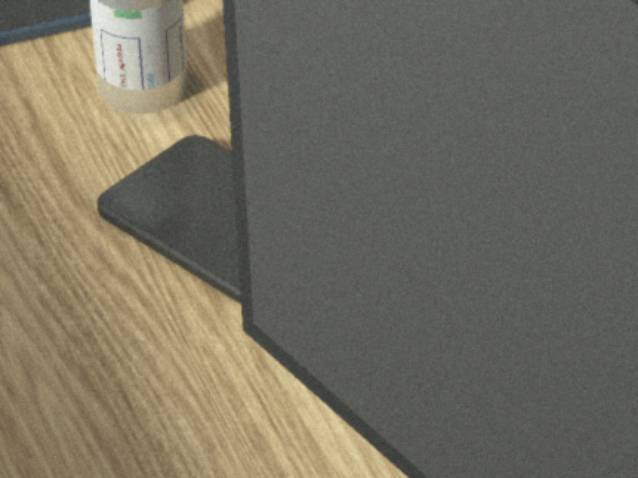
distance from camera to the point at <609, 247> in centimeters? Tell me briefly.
The point at <609, 247> sits about 138 cm away.
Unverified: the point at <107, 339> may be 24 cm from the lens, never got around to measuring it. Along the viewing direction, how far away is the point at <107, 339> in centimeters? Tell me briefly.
It's about 178 cm away.
